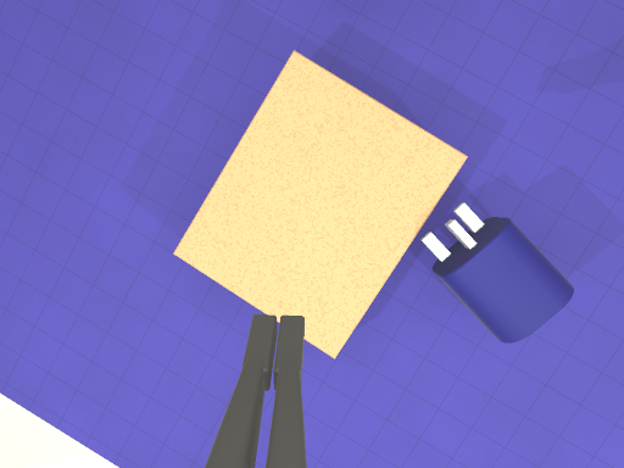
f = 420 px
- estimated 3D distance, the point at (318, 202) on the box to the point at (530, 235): 11.6 cm
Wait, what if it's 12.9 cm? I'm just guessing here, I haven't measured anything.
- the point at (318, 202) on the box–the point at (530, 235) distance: 11.6 cm
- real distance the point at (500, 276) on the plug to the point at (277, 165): 11.4 cm
